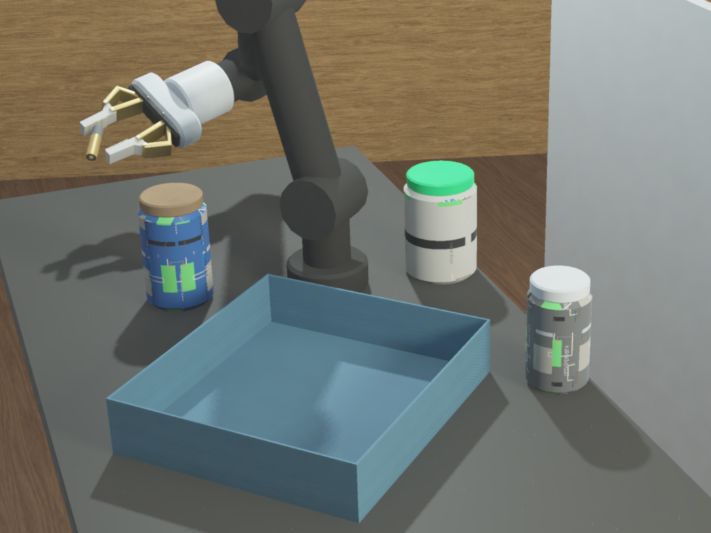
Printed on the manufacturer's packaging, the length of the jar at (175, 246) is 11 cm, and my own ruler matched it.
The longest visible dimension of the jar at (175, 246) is 11 cm.
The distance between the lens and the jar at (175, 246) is 118 cm.
